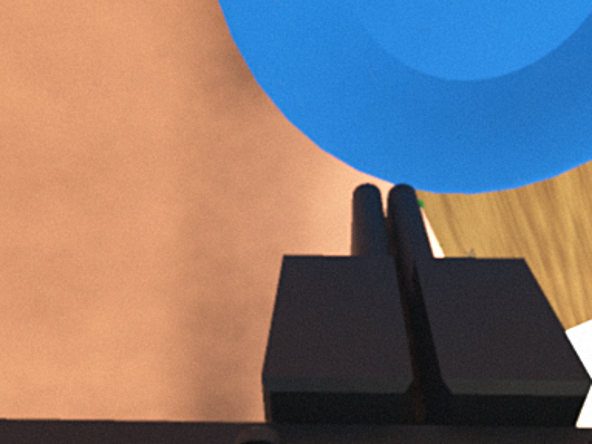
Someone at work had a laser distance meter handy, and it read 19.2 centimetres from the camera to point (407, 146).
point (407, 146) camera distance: 19.2 centimetres.
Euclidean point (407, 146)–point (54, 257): 17.8 centimetres.
